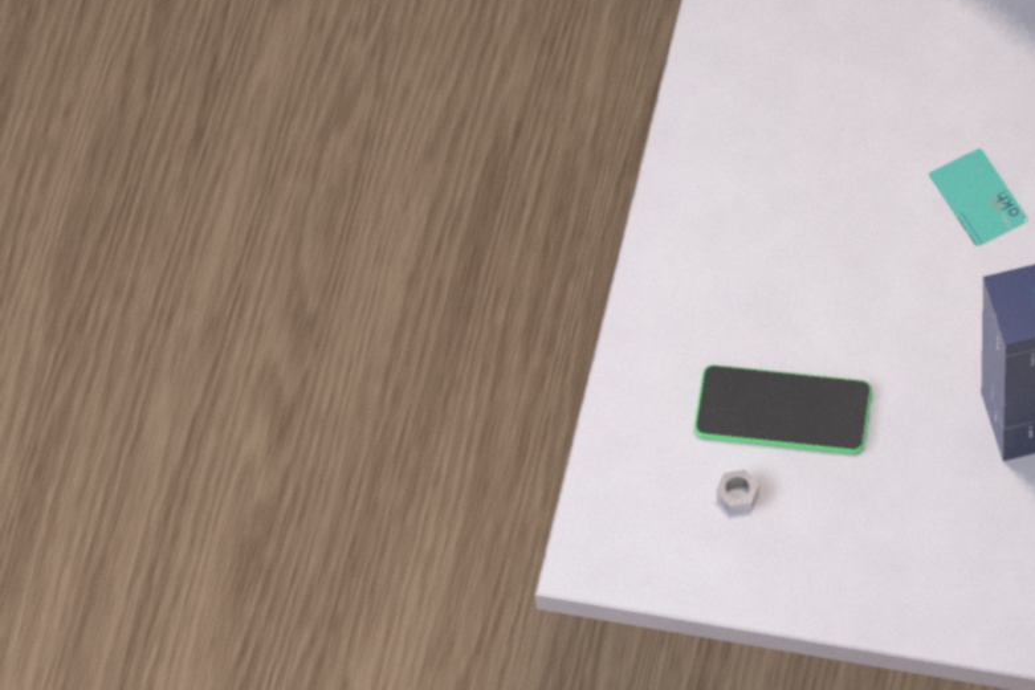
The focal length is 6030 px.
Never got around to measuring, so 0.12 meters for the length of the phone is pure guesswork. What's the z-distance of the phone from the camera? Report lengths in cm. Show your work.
True size ≈ 14.5 cm
Edges: (699, 400), (868, 418)
Size in pixels = sqrt((868 - 699)^2 + (418 - 400)^2) = 170 px
Distance = focal length * true size / size in pixels = 6030 * 14.5 / 170 = 514.3 cm
